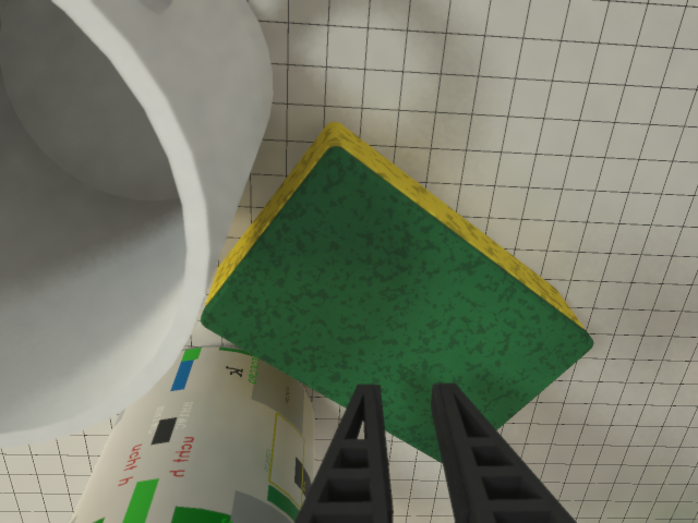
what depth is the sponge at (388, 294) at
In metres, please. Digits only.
0.166

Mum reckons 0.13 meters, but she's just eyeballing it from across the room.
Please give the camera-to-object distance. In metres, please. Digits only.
0.166

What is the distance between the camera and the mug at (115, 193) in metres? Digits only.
0.18

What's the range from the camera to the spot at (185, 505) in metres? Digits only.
0.147

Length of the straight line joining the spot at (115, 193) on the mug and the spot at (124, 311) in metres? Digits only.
0.074

